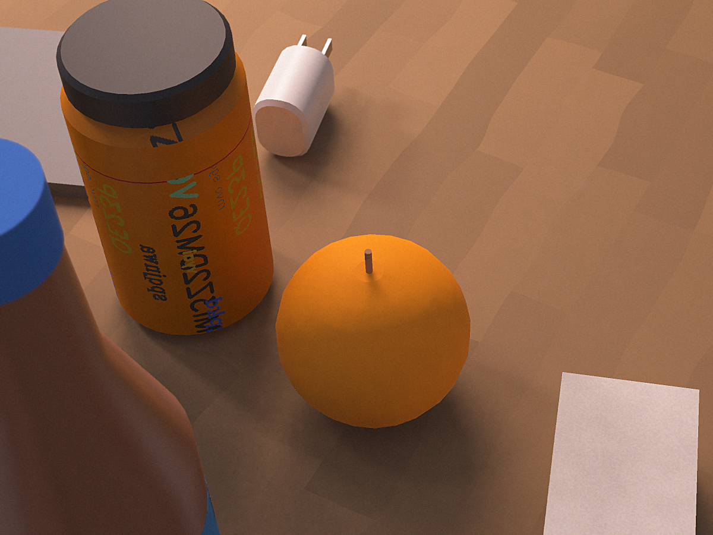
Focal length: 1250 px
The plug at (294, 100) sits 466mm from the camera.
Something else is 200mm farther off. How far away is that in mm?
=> 666mm
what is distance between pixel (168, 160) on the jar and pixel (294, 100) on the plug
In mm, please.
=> 112mm
